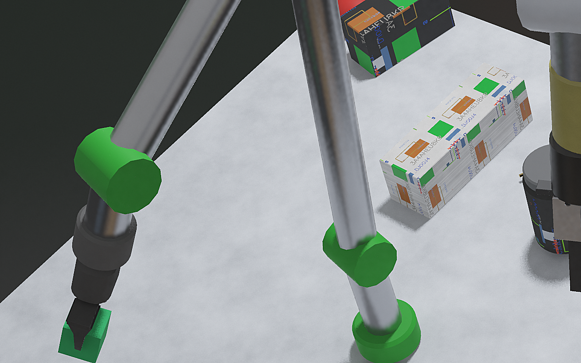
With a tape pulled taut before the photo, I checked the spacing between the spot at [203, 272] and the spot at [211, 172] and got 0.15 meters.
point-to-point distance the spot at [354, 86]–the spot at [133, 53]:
1.07 meters
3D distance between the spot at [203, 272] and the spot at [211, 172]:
0.15 meters
